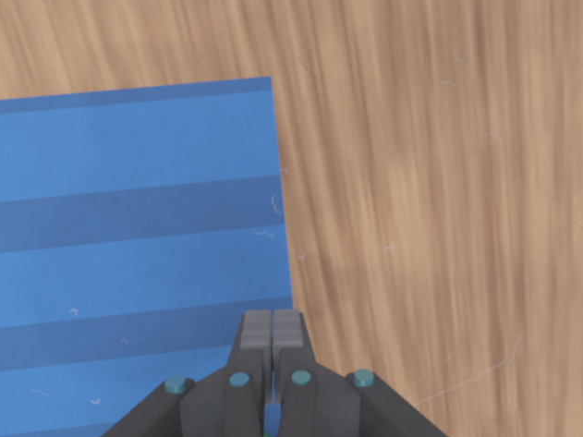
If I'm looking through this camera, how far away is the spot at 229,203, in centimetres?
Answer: 17.6 centimeters.
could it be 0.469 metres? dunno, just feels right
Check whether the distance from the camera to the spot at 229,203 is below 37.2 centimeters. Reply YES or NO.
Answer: YES.
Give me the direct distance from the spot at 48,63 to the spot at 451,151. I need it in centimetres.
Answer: 17.3 centimeters.
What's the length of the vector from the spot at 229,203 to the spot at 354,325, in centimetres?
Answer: 8.6 centimeters.
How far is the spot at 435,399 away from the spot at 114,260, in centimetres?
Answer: 17.7 centimeters.
